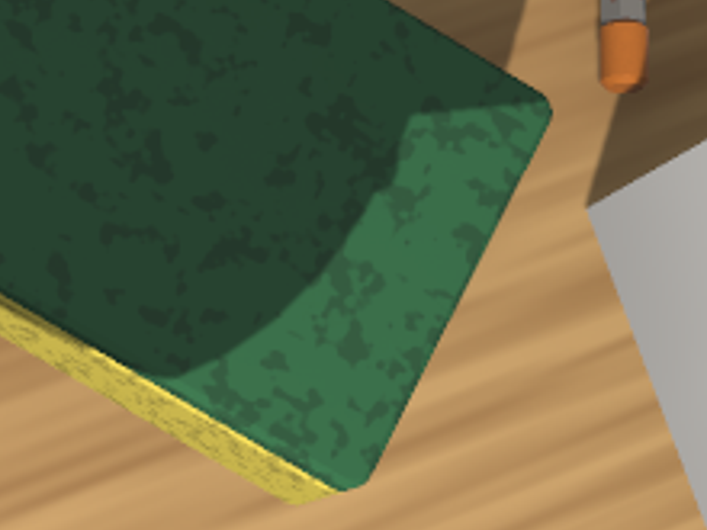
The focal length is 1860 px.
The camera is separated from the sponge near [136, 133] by 9.4 inches.
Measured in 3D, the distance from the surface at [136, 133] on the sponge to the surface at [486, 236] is 1.9 inches.
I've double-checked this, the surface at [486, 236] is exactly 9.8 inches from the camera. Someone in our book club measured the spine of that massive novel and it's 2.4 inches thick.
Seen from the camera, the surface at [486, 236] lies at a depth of 9.8 inches.
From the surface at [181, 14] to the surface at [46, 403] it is 2.3 inches.
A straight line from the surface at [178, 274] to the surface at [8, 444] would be 1.6 inches long.
